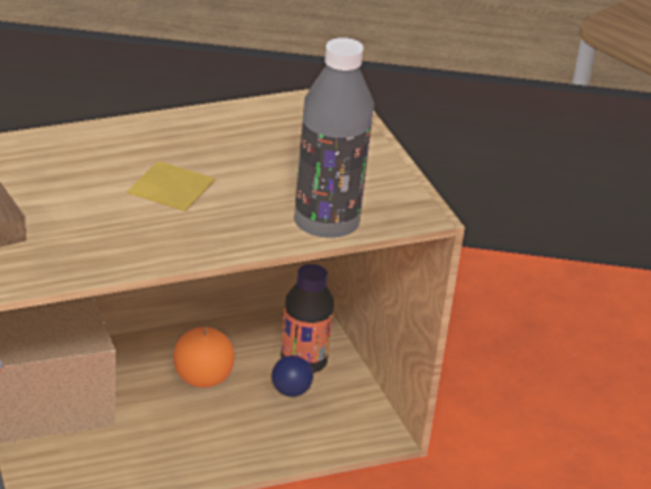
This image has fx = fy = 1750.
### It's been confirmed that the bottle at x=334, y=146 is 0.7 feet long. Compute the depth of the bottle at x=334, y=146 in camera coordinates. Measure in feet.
~5.9 feet

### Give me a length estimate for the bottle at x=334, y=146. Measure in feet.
0.7 feet

